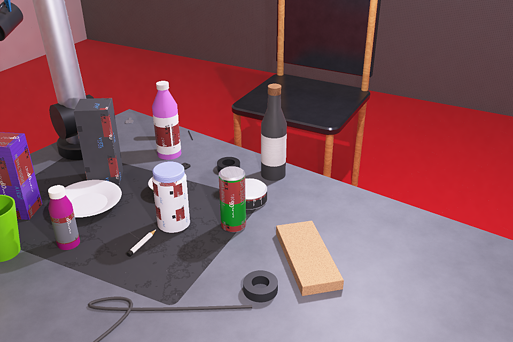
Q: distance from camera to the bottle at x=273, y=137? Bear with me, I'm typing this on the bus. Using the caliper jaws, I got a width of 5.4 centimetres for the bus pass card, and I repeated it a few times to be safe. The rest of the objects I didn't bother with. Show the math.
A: True span ≈ 5.7 cm
Opposite edges: (261, 132), (286, 132)
Span in pixels = 286 − 261 = 25 px
Focal length ≈ 540 px
Distance from the camera = focal length × true span / span in pixels = 540 × 5.7 / 25 = 123.1 cm
